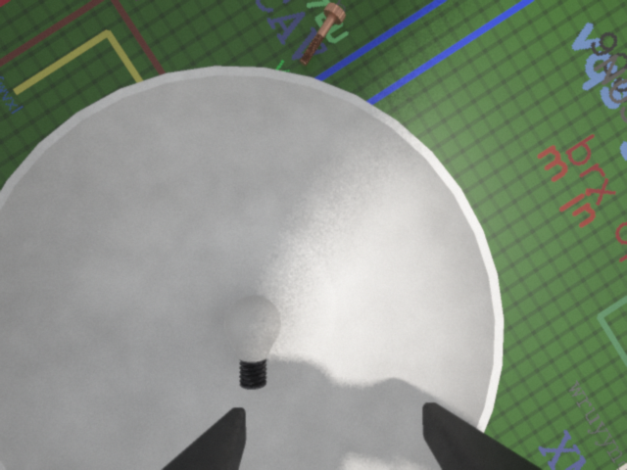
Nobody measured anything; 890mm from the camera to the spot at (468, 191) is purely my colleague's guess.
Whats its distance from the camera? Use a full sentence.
The spot at (468, 191) has a depth from the camera of 200mm.
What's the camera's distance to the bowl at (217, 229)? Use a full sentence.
Along the camera's viewing axis, the bowl at (217, 229) is 193mm out.
